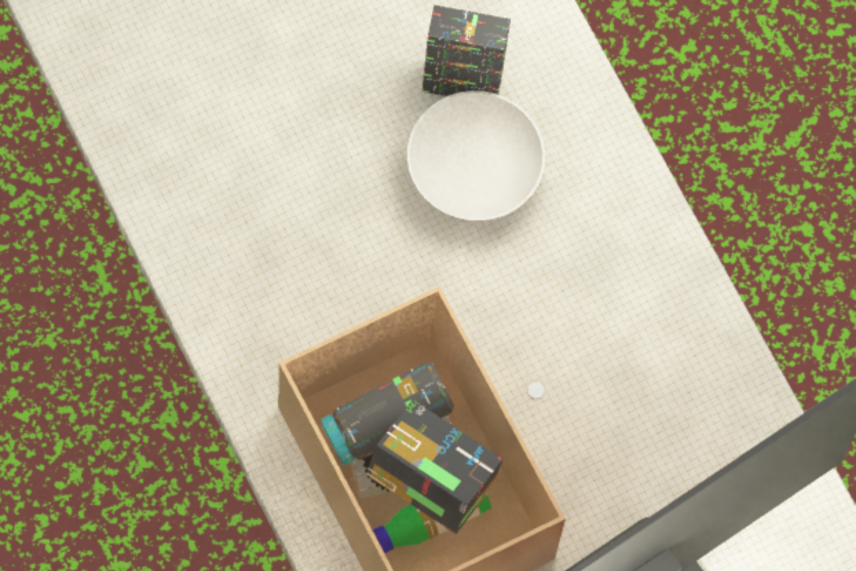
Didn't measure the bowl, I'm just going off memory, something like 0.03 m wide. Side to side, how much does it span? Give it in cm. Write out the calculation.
Distance ≈ 475.3 cm
Endpoints: (408, 155), (544, 155)
Span in pixels = 544 - 408 = 136 px
Focal length ≈ 4100 px
True span = distance * span in pixels / focal length = 475.3 * 136 / 4100 = 15.8 cm
